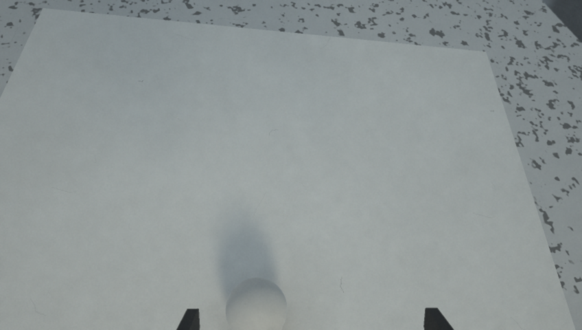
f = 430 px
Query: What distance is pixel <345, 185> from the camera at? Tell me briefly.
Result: 30.3 centimetres, roughly.
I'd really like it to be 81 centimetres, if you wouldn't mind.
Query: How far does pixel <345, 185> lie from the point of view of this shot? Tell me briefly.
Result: Depth: 30.3 centimetres.
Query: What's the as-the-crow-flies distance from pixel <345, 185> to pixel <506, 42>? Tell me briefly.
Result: Approximately 23.4 centimetres.
